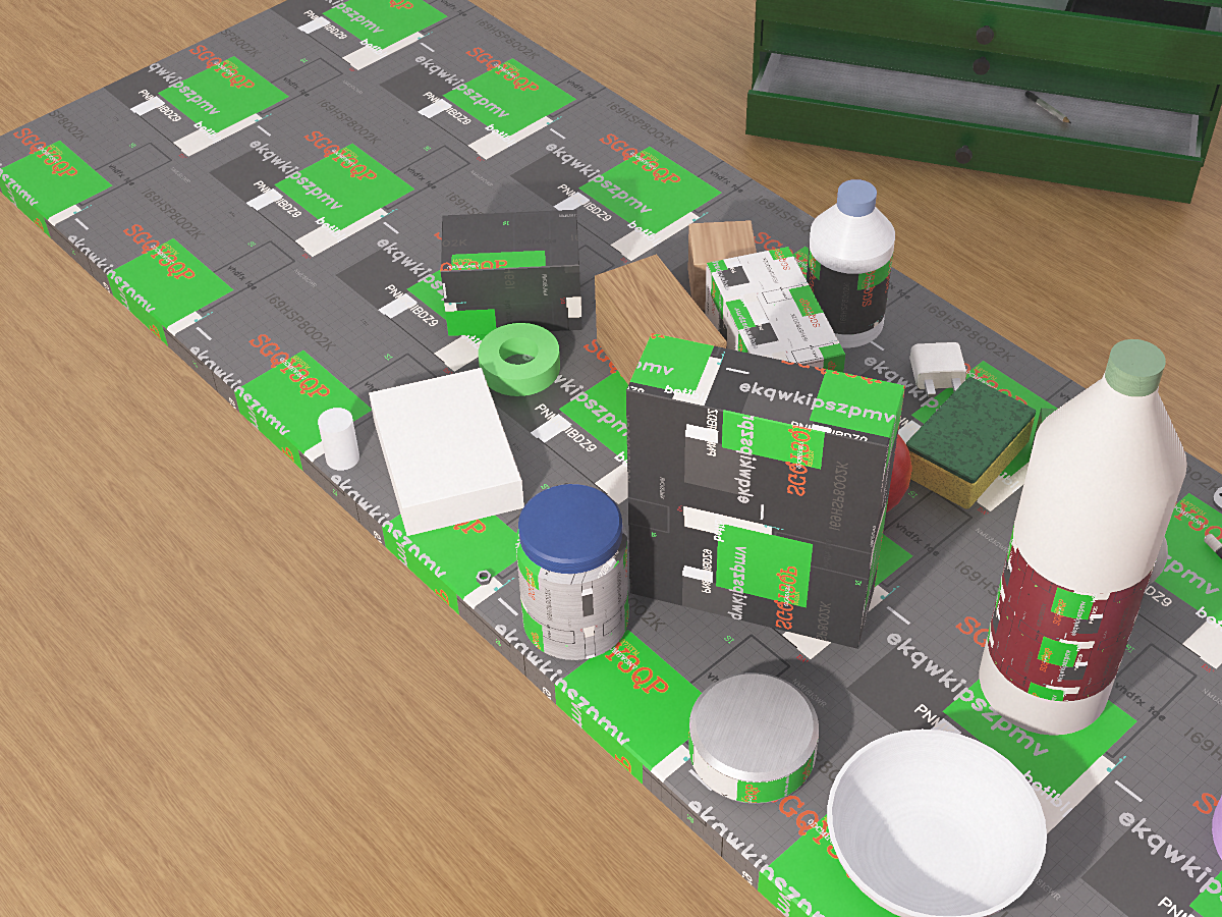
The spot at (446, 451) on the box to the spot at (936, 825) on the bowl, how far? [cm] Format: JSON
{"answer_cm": 45.4}
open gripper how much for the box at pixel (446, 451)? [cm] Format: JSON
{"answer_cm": 9.2}
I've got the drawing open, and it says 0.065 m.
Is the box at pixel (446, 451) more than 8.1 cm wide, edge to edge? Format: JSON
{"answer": false}
